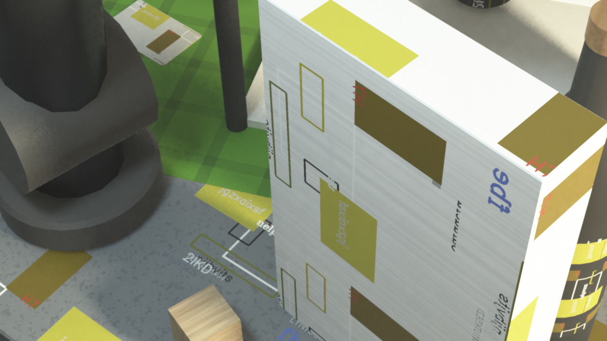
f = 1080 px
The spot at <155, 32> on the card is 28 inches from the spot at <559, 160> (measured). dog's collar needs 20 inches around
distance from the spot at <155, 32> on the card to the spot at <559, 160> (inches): 28
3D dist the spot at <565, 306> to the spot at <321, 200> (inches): 8.7
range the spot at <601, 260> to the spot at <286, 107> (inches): 10.7
